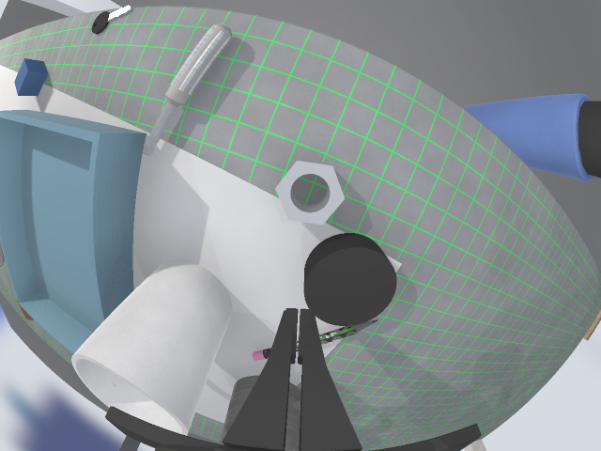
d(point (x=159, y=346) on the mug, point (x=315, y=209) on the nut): 10.7 centimeters
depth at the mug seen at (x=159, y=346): 8.7 centimeters
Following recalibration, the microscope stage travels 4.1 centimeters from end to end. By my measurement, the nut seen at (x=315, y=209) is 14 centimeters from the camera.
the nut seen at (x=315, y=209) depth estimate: 14 centimeters
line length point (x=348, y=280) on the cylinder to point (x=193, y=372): 10.6 centimeters
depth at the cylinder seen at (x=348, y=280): 14.2 centimeters
